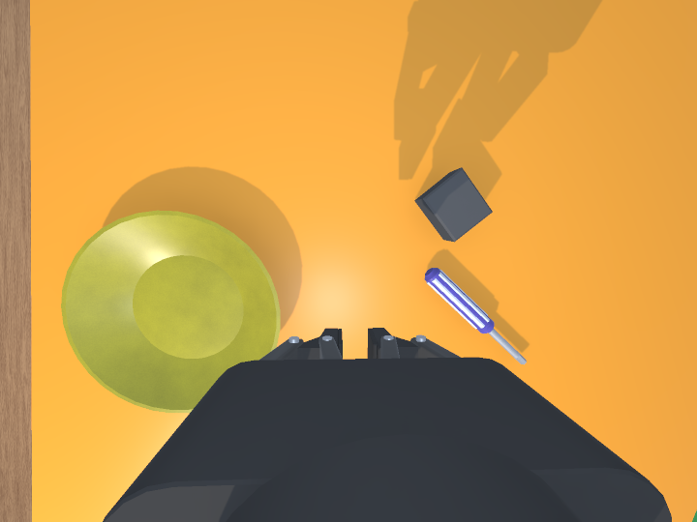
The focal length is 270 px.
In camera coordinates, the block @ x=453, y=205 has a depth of 0.197m.
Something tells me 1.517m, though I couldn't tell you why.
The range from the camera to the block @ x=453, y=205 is 0.197m.
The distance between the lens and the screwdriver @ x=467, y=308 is 0.22m.
